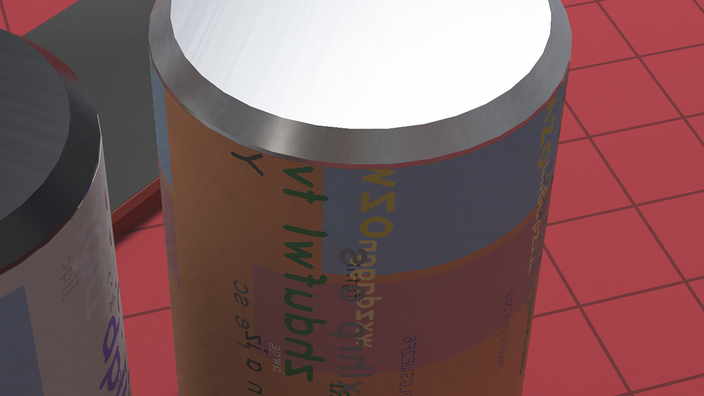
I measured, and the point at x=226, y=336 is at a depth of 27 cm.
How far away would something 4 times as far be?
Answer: 108 cm
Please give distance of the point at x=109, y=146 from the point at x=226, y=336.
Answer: 11.6 cm
